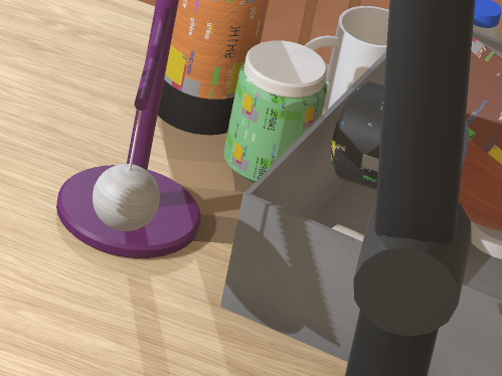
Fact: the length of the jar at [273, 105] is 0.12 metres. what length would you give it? 0.12 metres
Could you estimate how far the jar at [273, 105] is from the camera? Around 3.79 metres
